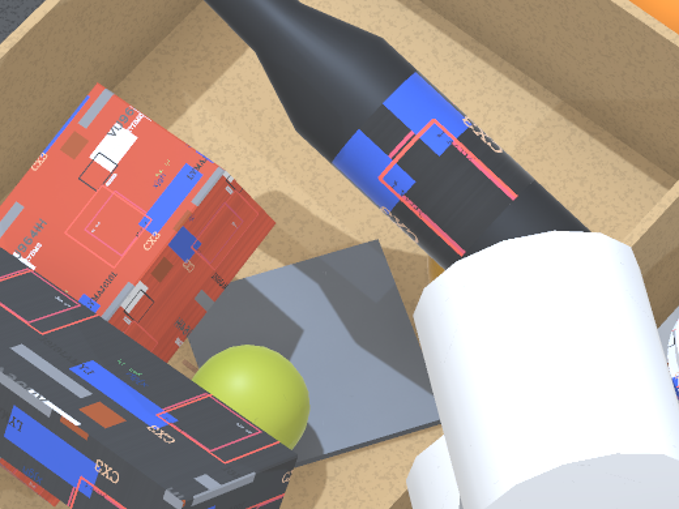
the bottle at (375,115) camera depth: 2.2 m.
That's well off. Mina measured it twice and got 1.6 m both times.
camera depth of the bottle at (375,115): 1.6 m.
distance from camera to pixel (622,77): 1.69 m.
